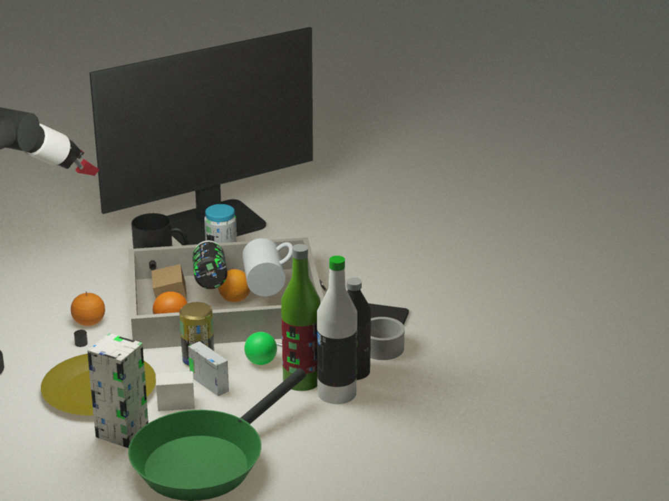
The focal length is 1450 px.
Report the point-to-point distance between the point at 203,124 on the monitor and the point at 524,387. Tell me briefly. Around 1 metre.
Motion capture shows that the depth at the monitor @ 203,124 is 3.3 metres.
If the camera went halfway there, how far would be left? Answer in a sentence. That comes to 1.65 metres.
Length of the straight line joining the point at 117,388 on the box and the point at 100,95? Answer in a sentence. I get 0.8 metres.
